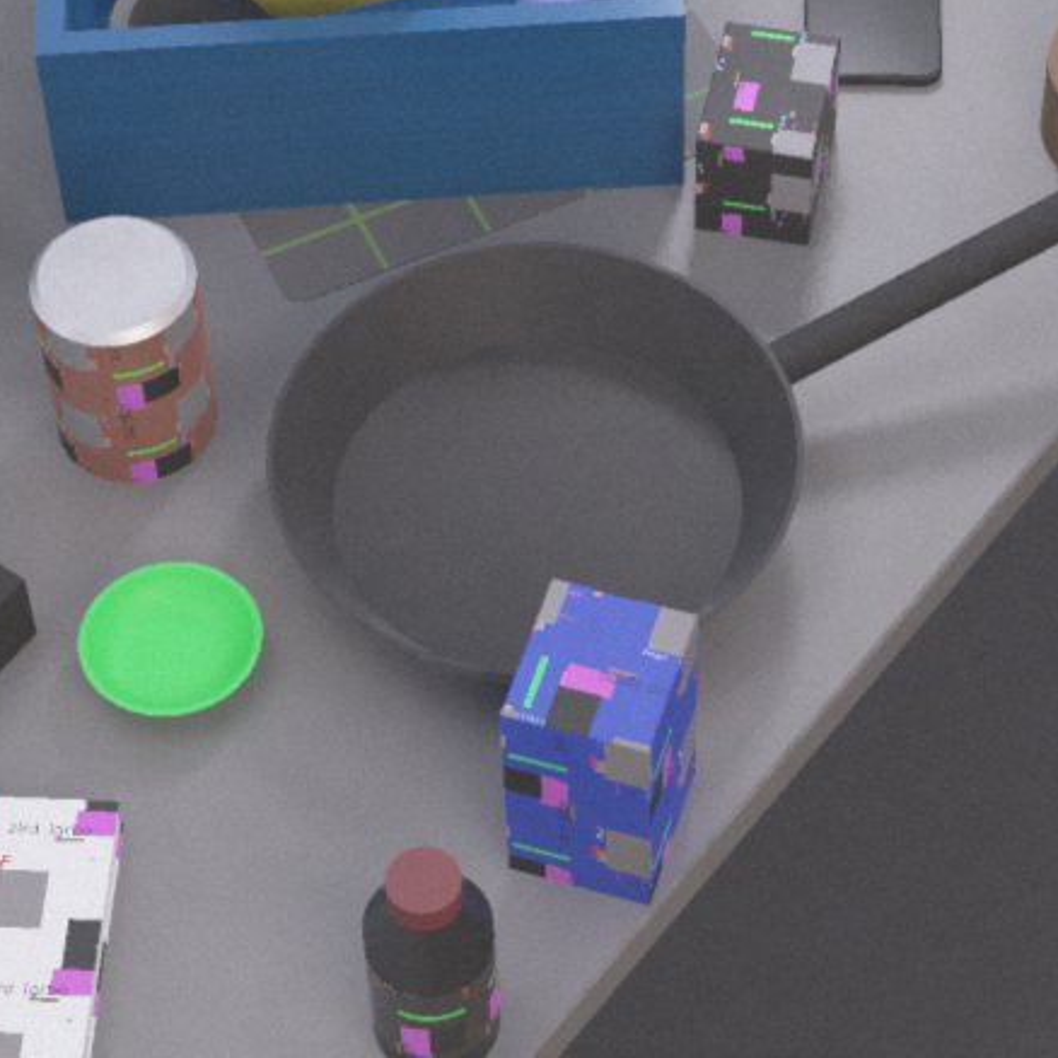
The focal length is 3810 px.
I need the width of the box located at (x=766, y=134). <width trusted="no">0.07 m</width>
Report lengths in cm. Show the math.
Depth: about 178.1 cm
Edges: (701, 123), (830, 143)
Apparent size = sqrt((830 - 701)^2 + (143 - 123)^2) = 131 px
Actual size = depth * apparent size / focal length = 178.1 * 131 / 3810 = 6.1 cm
